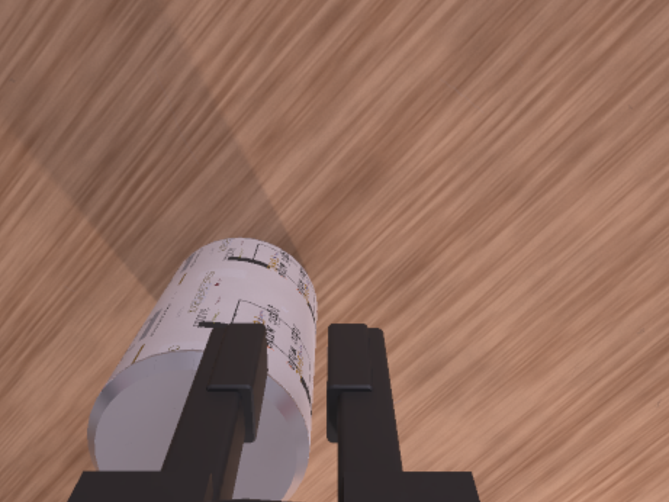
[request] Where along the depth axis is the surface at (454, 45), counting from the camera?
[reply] Roughly 24.7 cm.
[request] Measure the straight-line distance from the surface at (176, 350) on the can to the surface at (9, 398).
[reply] Roughly 18.9 cm.
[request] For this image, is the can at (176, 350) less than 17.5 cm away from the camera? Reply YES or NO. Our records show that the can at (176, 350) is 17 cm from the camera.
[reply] YES.
